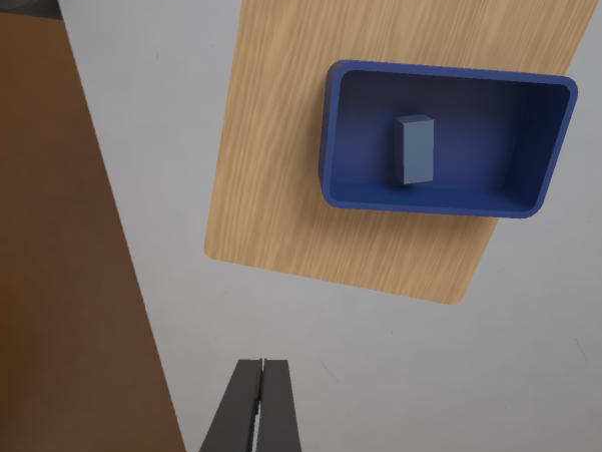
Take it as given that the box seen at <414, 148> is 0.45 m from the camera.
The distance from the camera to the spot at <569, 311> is 0.602 m.
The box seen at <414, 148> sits 0.45 m from the camera.
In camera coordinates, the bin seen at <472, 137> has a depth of 0.493 m.
